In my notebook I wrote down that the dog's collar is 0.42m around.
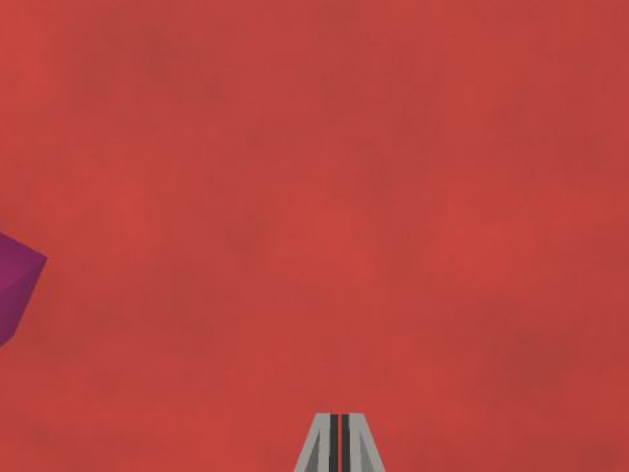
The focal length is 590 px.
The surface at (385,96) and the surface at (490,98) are 0.04m apart.
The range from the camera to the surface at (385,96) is 0.2m.
